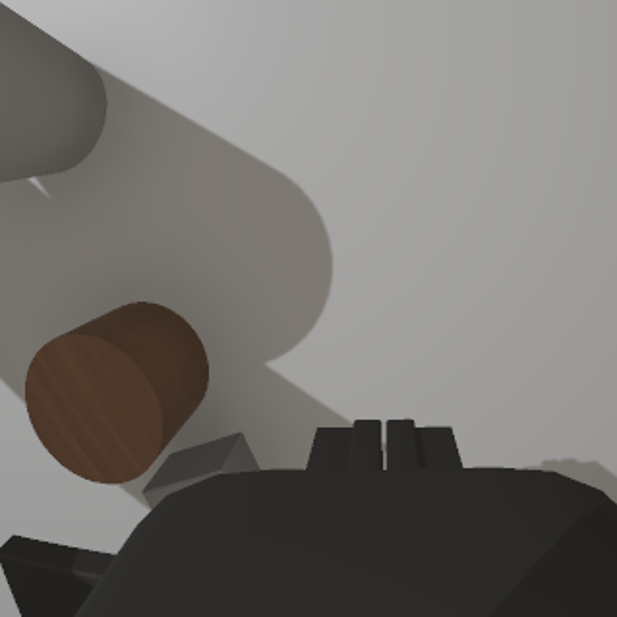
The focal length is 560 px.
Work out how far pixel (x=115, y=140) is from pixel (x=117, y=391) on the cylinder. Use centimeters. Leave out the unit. 10
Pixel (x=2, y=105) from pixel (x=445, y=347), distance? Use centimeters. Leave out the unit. 17.1
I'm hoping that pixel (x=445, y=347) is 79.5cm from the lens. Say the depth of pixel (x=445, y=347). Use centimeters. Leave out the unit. 20.7
